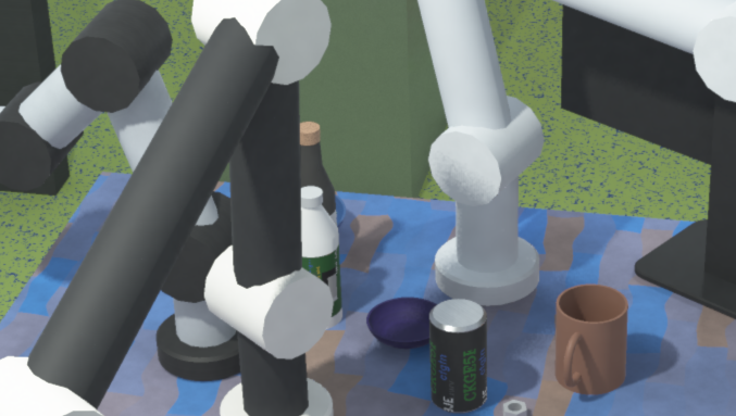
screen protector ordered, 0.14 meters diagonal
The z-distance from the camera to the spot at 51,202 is 4.16 meters.
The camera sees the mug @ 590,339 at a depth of 2.31 meters.
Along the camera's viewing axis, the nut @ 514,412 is 2.3 meters out.
